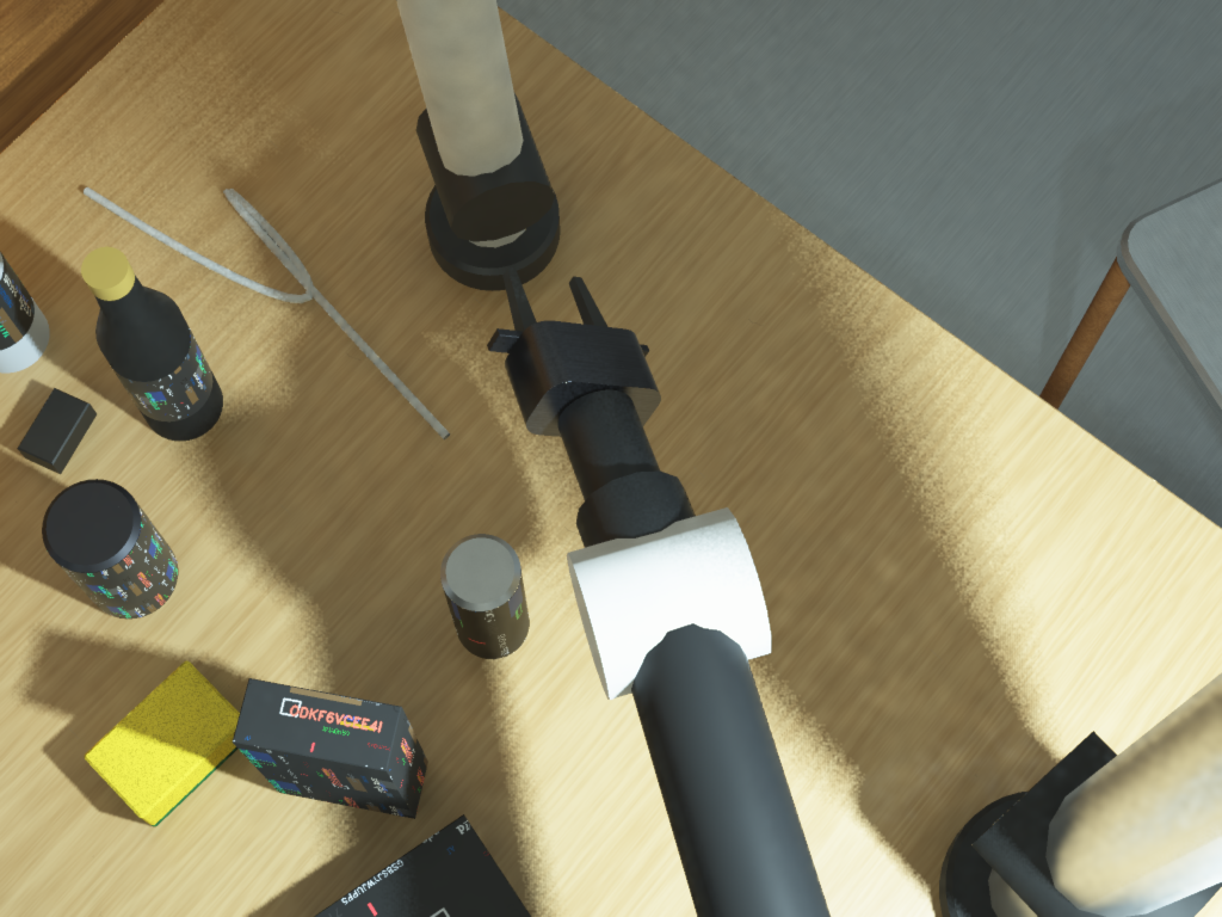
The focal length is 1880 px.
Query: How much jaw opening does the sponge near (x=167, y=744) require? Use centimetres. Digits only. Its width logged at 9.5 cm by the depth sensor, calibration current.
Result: 9.5
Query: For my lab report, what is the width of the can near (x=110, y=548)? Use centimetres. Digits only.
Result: 6.5
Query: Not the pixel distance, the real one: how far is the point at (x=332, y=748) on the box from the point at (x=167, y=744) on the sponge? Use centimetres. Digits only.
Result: 19.1
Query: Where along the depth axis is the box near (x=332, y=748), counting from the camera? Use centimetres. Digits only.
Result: 115.7
